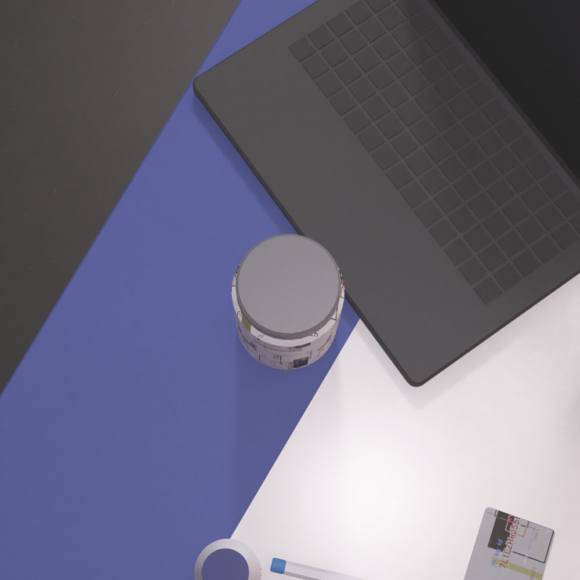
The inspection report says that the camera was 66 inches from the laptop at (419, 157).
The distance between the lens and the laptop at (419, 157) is 66 inches.
